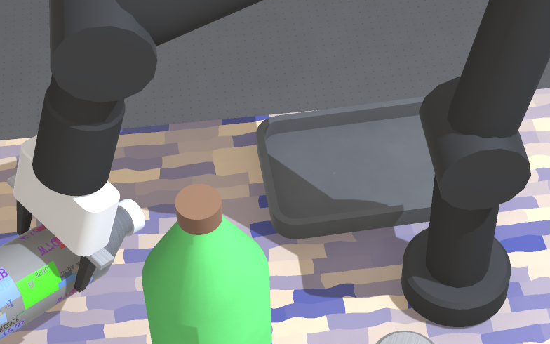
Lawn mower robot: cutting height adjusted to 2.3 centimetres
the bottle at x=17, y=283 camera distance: 102.2 centimetres
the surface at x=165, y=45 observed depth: 227.4 centimetres
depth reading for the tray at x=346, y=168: 126.7 centimetres
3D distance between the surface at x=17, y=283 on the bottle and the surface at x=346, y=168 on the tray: 37.5 centimetres
